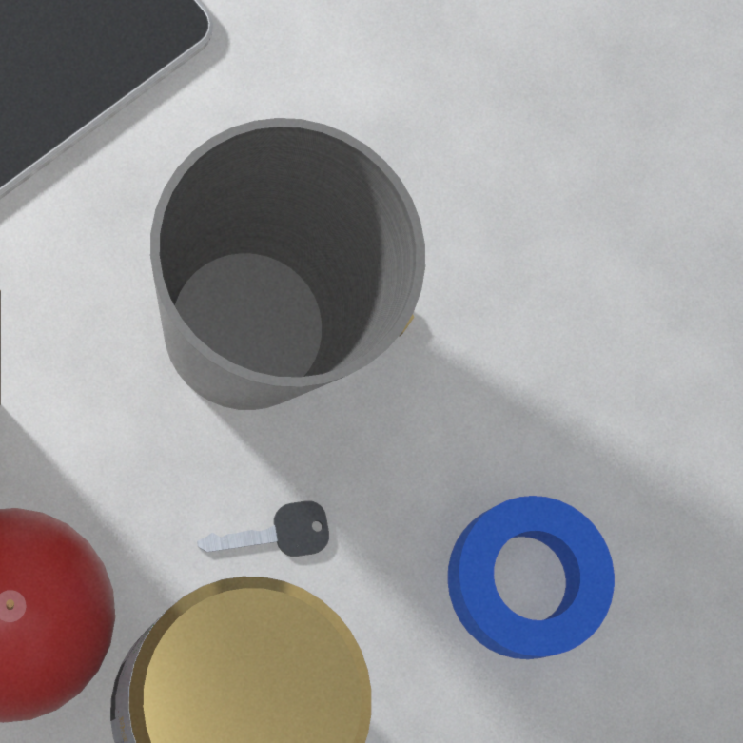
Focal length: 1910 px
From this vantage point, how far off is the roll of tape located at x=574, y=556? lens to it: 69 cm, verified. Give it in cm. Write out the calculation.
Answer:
Depth ≈ 69.0 cm, as given
So the depth is 69.0 cm.
